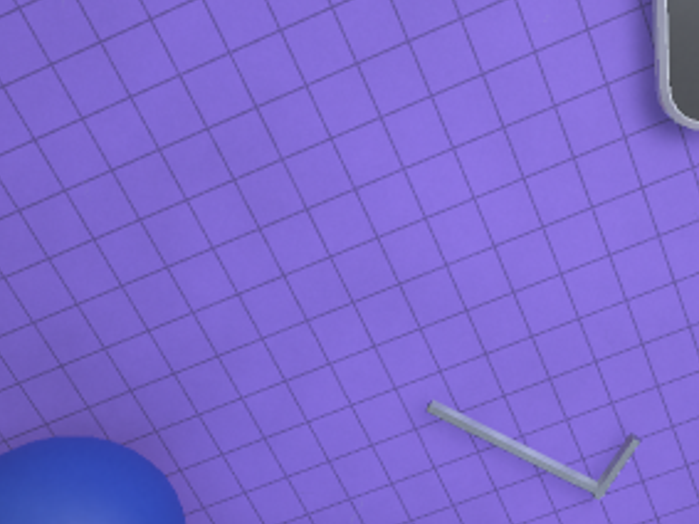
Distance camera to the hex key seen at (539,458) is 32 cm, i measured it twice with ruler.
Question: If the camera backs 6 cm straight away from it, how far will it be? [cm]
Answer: 38

